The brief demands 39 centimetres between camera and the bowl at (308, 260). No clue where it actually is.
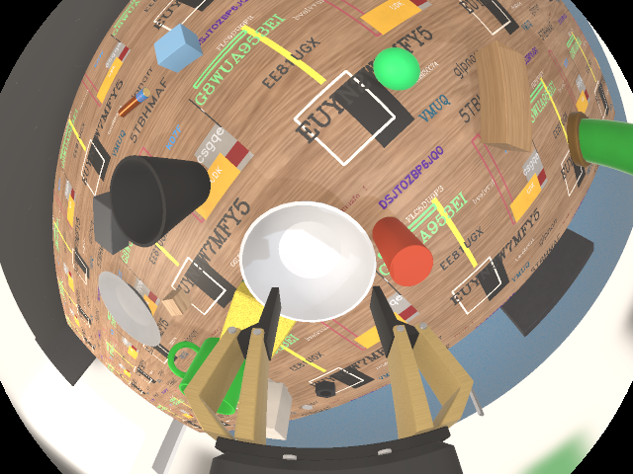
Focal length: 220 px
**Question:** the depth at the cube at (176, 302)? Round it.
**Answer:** 23 centimetres

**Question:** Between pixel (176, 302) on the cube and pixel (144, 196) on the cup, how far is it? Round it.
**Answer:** 14 centimetres

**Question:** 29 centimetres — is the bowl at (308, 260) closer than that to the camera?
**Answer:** yes

